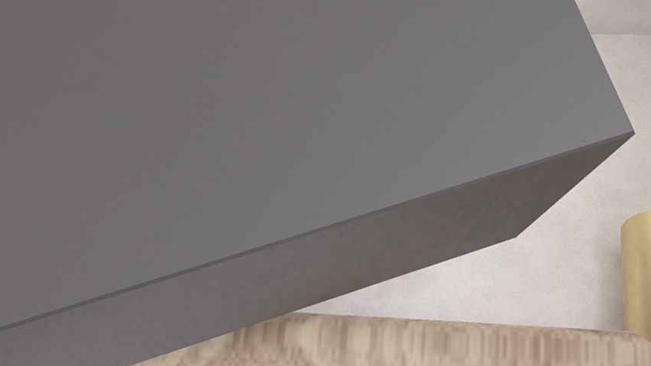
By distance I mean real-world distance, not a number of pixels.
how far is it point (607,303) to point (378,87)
Around 17.6 cm.
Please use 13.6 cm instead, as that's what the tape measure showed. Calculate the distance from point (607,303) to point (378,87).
13.6 cm.
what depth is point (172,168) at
Around 23.6 cm.
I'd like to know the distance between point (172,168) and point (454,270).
Around 14.6 cm.
